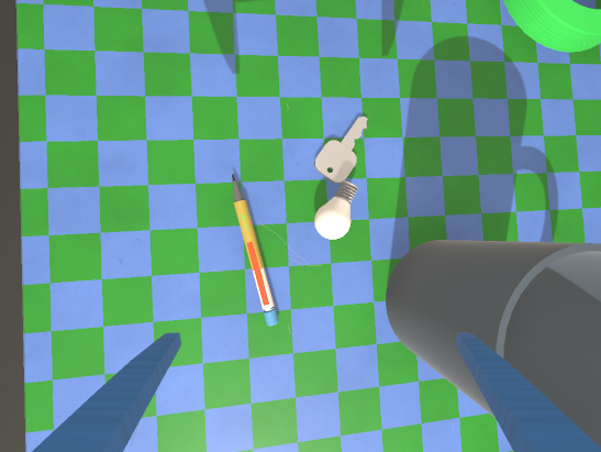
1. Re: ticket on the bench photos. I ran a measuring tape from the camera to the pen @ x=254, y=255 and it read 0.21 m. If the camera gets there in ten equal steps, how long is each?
0.021 m.
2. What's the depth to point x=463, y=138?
0.235 m.
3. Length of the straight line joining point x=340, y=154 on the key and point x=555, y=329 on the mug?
0.161 m.
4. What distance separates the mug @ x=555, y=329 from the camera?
0.18 m.
